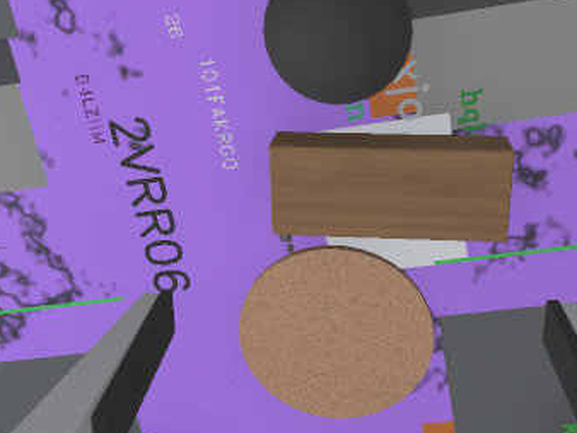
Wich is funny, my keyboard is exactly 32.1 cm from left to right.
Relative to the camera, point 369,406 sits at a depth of 35 cm.
